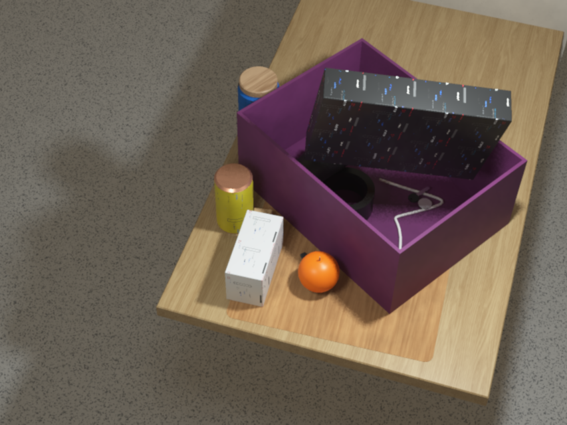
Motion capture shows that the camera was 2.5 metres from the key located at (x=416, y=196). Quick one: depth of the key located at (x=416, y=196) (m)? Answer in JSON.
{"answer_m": 2.5}

